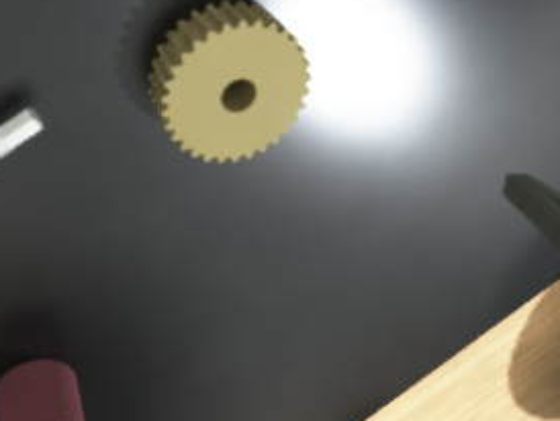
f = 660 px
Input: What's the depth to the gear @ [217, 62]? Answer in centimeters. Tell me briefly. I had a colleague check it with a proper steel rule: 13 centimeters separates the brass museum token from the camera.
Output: About 16.7 centimeters.
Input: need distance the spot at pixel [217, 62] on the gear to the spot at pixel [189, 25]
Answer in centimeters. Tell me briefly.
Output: About 1.3 centimeters apart.
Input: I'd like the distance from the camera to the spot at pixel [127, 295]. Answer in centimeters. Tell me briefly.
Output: The depth is 22.6 centimeters.
